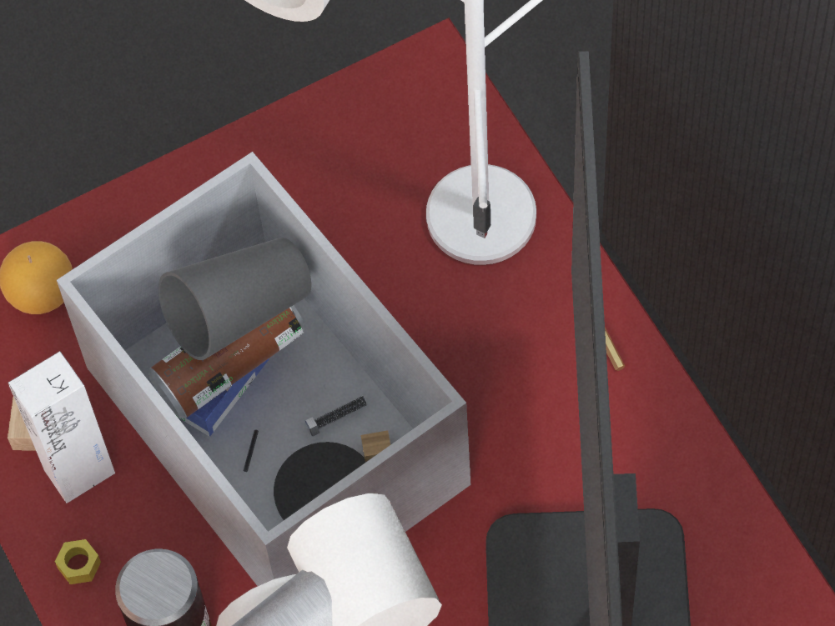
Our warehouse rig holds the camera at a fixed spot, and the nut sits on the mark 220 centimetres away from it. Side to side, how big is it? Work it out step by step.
Depth ≈ 220.0 cm (from the question)
Opposite edges: (62, 574), (93, 549)
Apparent span = √((93 − 62)² + (574 − 549)²) = 40 px
Focal length ≈ 2620 px
Physical span = depth × apparent span / focal length = 220.0 × 40 / 2620 = 3.4 cm
